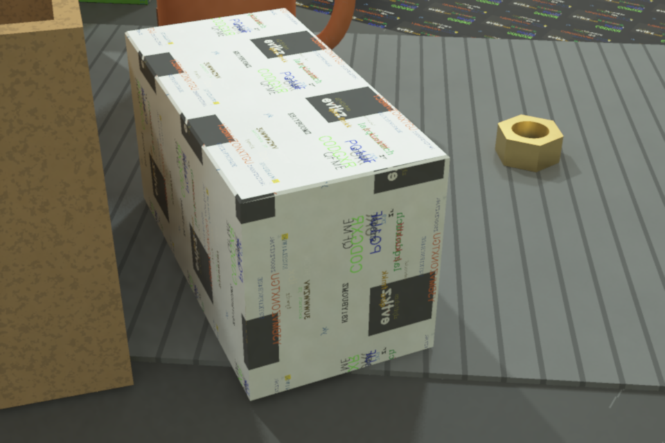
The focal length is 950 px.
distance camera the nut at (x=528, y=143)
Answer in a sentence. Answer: In camera coordinates, the nut at (x=528, y=143) has a depth of 41.1 centimetres.
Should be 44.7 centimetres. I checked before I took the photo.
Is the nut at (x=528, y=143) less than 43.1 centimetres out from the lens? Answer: no
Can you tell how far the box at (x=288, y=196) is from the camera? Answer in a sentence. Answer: Along the camera's viewing axis, the box at (x=288, y=196) is 28.4 centimetres out.
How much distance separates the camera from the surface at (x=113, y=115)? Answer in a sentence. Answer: The distance from the camera to the surface at (x=113, y=115) is 49.9 centimetres.
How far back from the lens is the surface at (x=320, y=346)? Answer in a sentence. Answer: The surface at (x=320, y=346) is at a depth of 32.2 centimetres.
